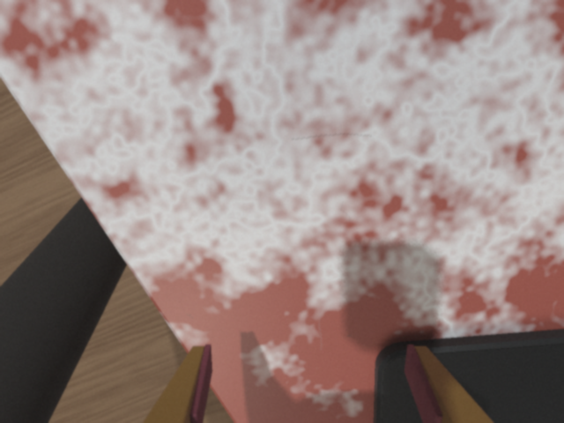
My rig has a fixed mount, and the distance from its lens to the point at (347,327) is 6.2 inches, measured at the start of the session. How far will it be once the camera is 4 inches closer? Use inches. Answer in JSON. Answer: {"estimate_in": 2.2}
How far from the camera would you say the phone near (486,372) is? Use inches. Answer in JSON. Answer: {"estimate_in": 6.3}
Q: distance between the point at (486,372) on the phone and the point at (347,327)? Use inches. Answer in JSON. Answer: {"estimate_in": 1.9}
